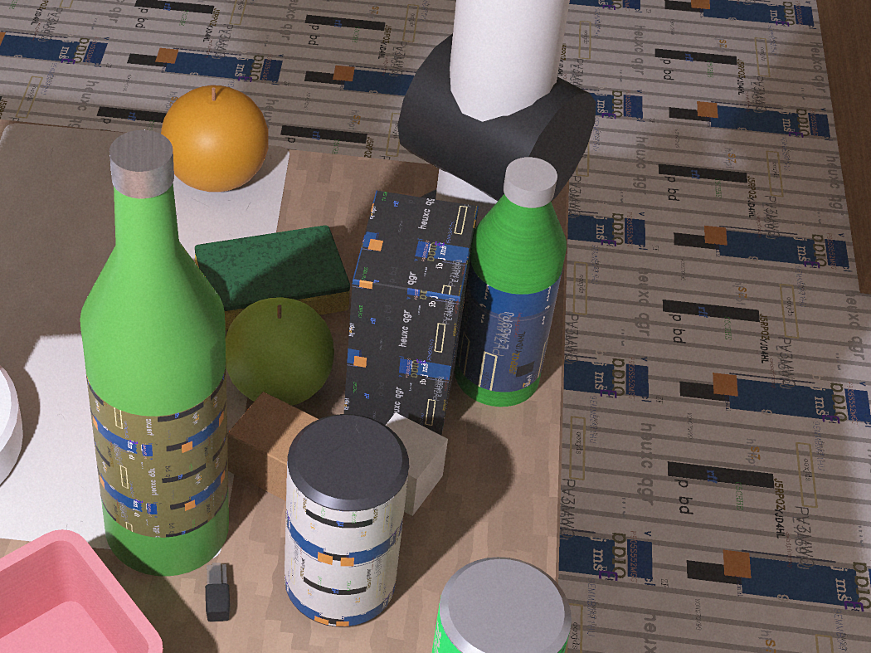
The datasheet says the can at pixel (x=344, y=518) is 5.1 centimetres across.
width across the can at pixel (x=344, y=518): 5.1 centimetres.
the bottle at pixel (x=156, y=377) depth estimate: 64.8 centimetres.
